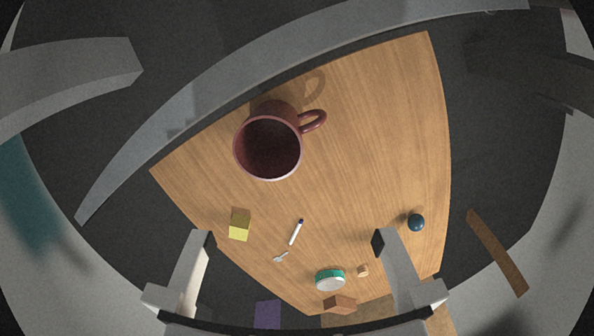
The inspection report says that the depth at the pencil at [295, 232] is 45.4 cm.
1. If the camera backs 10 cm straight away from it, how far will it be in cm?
55.4 cm.
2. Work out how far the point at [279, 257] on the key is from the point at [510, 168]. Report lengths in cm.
Approximately 314.8 cm.
